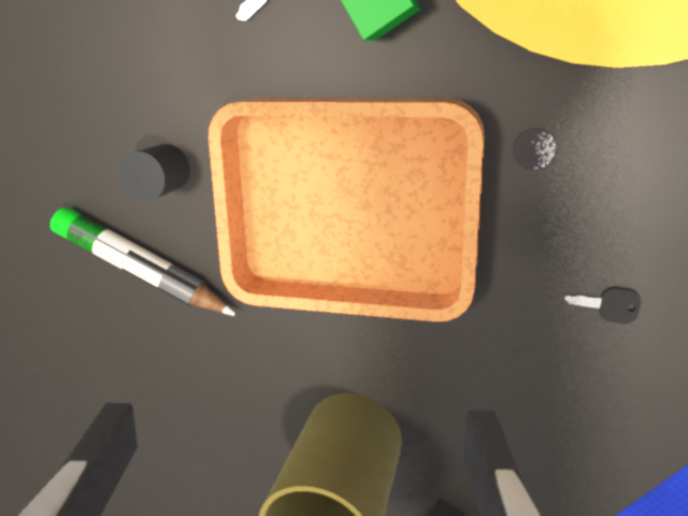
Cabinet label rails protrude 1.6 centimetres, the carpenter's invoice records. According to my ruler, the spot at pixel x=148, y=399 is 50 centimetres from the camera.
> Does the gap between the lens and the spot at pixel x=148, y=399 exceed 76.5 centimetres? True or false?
false
